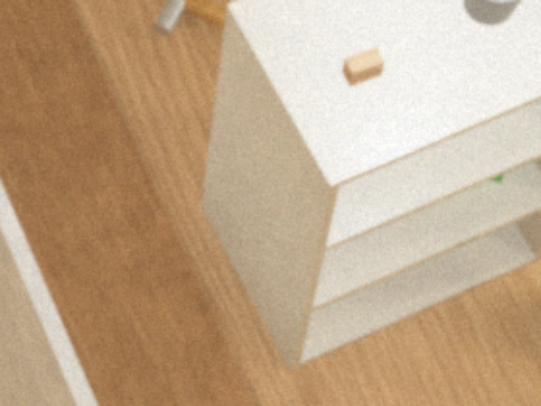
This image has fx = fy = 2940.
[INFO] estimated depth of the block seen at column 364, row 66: 10.7 ft.
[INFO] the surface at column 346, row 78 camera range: 10.7 ft.
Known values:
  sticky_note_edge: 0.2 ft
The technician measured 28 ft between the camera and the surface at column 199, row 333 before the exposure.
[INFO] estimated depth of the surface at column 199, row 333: 28 ft.
